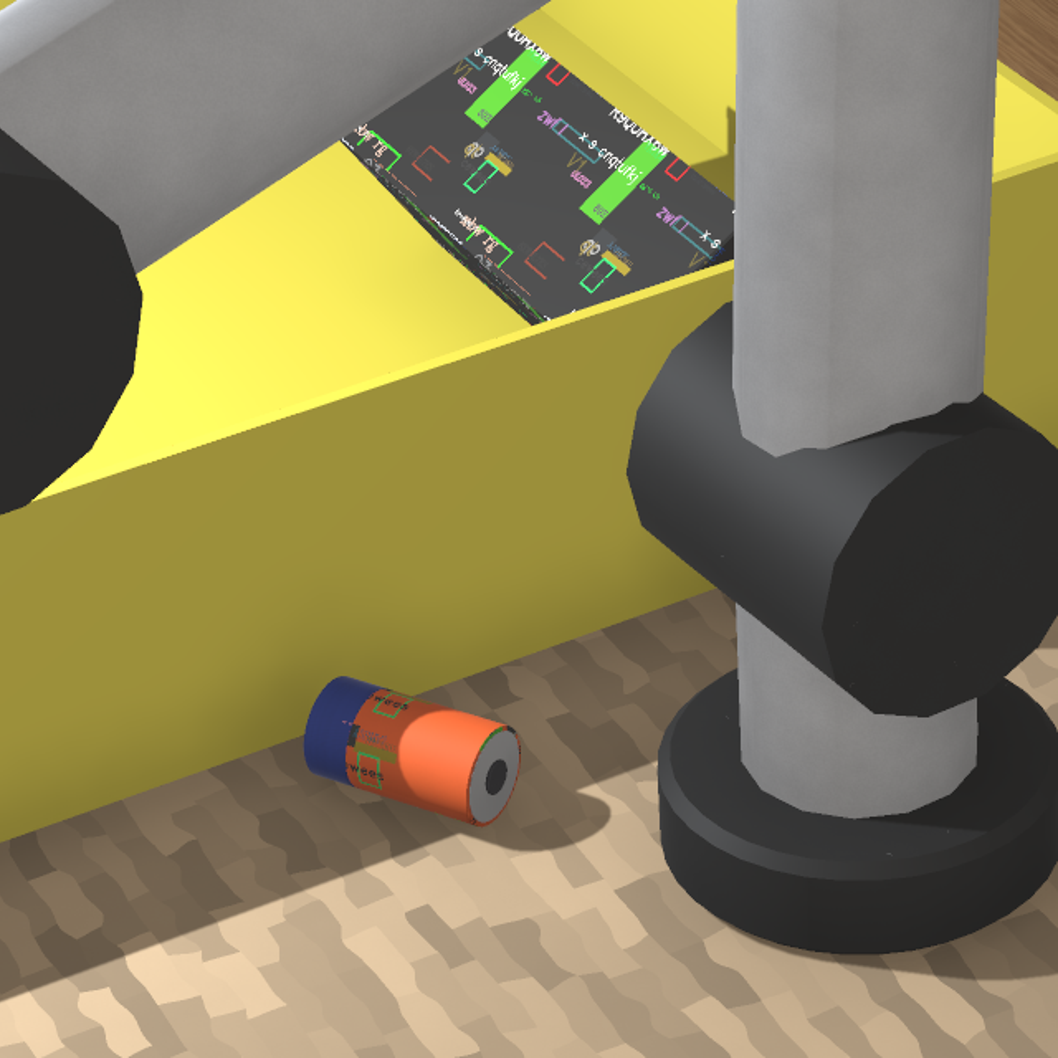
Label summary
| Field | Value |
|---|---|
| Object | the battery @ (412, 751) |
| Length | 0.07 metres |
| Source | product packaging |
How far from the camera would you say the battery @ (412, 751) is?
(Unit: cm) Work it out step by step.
Real size = 7.0 cm (given)
Opposite edges: (308, 717), (514, 783)
Apparent size = √((514 - 308)² + (783 - 717)²) = 216 px
Focal length ≈ 5110 px
Distance = focal length · real size / apparent size = 5110 · 7.0 / 216 = 165.6 cm
